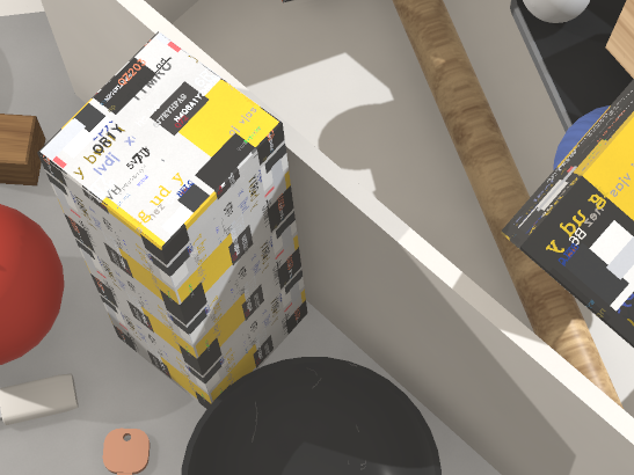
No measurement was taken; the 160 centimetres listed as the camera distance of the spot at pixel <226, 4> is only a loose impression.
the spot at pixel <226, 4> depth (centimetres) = 89
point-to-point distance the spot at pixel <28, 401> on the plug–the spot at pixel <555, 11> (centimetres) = 31
